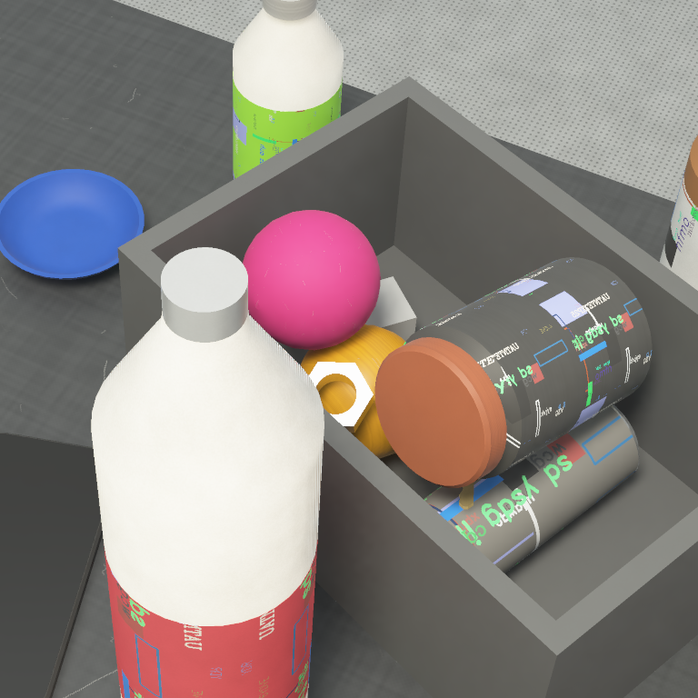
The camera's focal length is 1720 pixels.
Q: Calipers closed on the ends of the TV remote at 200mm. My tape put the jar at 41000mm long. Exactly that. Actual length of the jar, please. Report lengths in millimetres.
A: It looks closer to 139mm, so I'd double-check that 41000mm.
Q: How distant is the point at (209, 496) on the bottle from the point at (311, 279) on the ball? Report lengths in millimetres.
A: approx. 240mm
